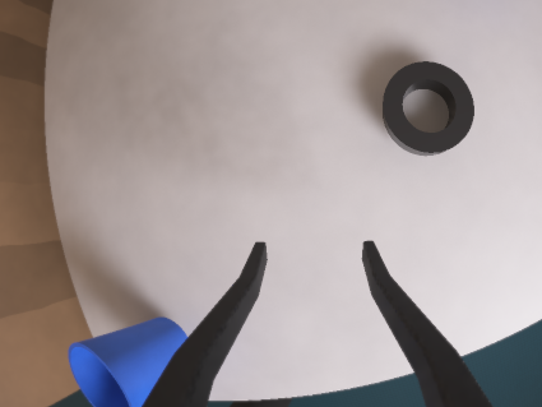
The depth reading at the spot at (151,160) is 9.3 inches.
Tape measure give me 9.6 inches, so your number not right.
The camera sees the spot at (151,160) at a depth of 9.6 inches.
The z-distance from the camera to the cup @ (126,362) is 6.7 inches.
